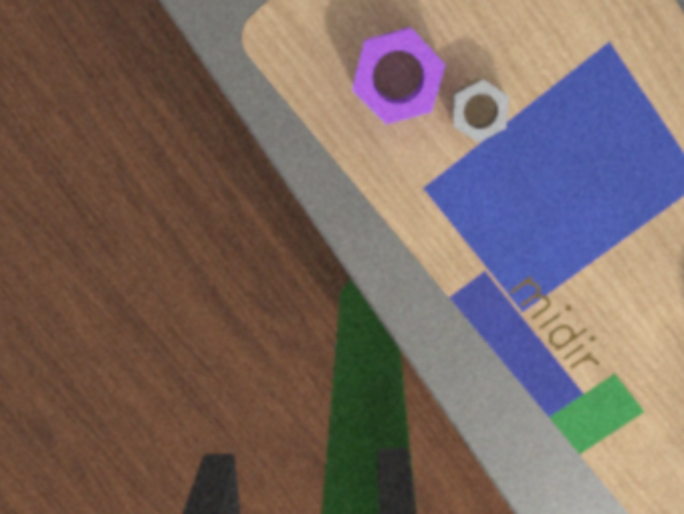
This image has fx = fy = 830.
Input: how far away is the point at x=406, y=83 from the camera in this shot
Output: It's about 16.2 inches away.
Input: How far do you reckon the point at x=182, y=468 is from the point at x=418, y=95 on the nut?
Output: Roughly 45.5 inches.
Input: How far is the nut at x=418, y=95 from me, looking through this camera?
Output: Close to 15.5 inches.
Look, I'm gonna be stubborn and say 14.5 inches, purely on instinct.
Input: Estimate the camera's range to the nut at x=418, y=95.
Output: I'd estimate 15.5 inches.
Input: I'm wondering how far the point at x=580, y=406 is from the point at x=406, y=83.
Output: Looks like 8 inches.
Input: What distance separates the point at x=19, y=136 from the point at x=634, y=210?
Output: About 41.2 inches, straight-line.
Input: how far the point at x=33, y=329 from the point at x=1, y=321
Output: approx 2 inches
